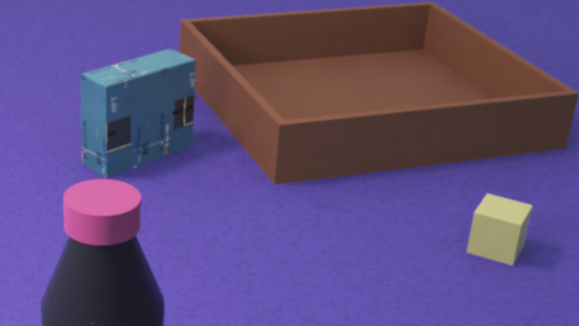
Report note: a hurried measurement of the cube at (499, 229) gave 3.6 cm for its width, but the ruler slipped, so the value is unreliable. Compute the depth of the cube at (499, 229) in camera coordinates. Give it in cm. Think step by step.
Actual span ≈ 3.4 cm
Edge pixels: (472, 222), (525, 236)
Apparent span = sqrt((525 - 472)^2 + (236 - 222)^2) = 55 px
Focal length ≈ 1070 px
Distance from the camera = focal length * actual span / apparent span = 1070 * 3.4 / 55 = 66.1 cm
